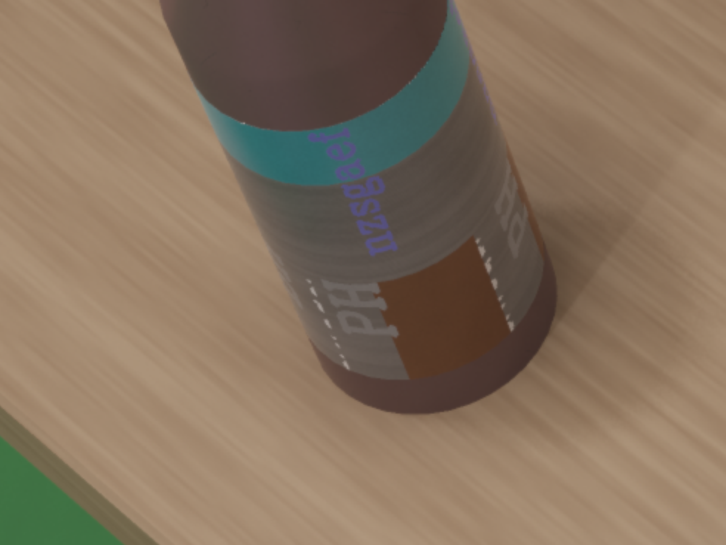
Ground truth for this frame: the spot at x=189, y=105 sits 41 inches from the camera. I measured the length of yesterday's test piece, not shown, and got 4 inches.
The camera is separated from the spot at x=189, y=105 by 41 inches.
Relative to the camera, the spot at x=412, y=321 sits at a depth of 38 inches.
